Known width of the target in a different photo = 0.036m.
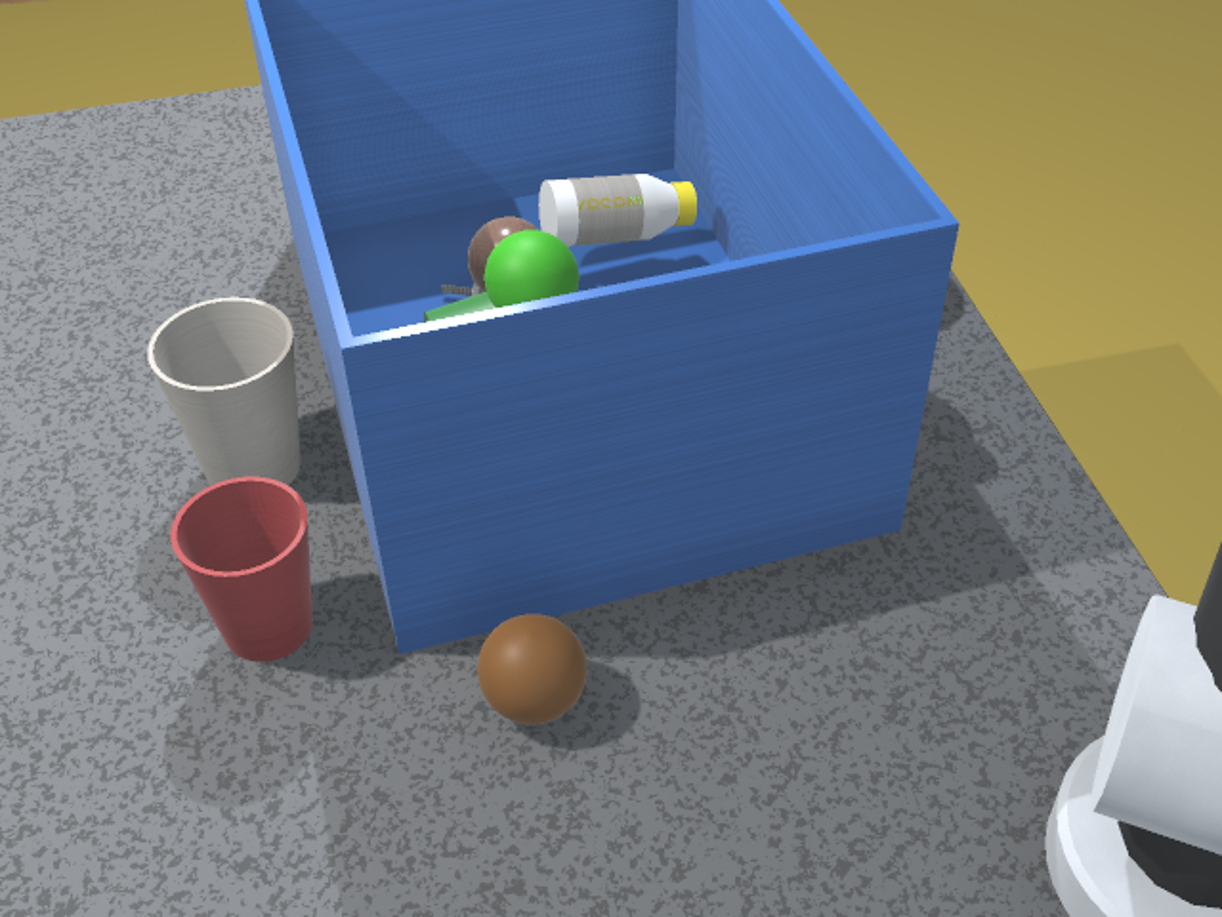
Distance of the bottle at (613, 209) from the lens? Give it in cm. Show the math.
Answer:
Real span ≈ 4.3 cm
Endpoints: (615, 177), (620, 242)
Apparent span = √((620 - 615)² + (242 - 177)²) = 65 px
Focal length ≈ 1450 px
Distance = focal length · real span / apparent span = 1450 · 4.3 / 65 = 95.9 cm
